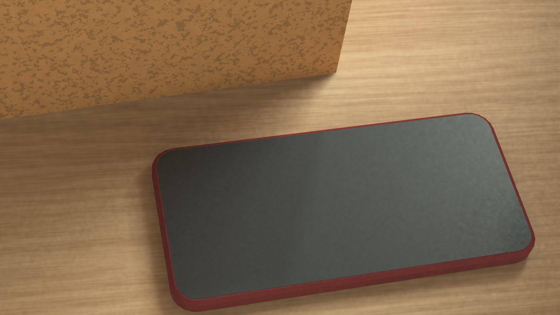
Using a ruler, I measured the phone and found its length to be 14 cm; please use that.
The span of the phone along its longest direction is 14 cm.
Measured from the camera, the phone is 37.2 cm away.
